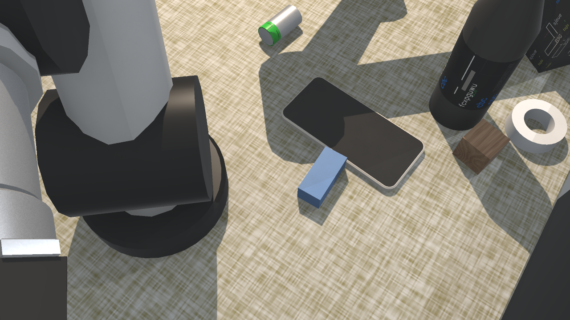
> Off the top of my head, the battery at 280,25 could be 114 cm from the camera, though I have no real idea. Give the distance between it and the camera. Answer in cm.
Around 57.4 cm
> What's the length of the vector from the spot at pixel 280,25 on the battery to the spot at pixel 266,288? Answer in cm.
Around 30.2 cm
